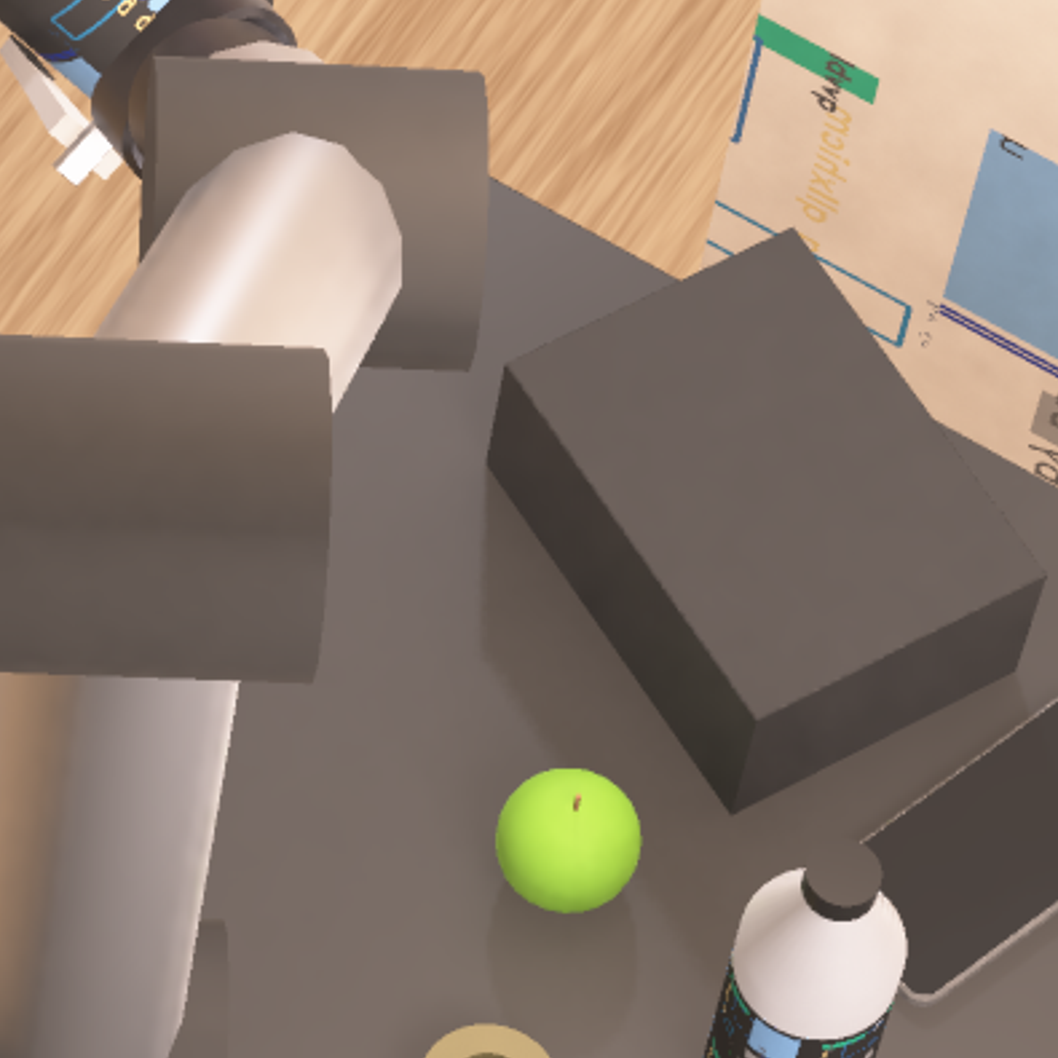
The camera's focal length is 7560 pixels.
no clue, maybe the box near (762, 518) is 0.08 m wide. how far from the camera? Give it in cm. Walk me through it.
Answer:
Actual size ≈ 16.4 cm
Edges: (600, 628), (921, 404)
Size in pixels = sqrt((921 - 600)^2 + (628 - 404)^2) = 391 px
Depth = focal length * actual size / size in pixels = 7560 * 16.4 / 391 = 317.1 cm
